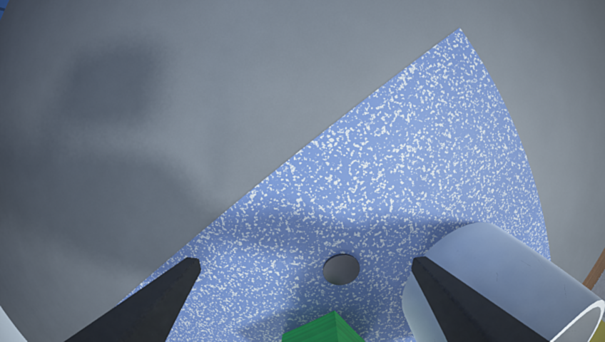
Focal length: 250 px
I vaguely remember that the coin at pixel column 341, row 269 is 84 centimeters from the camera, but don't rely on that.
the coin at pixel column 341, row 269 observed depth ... 12.4 centimeters
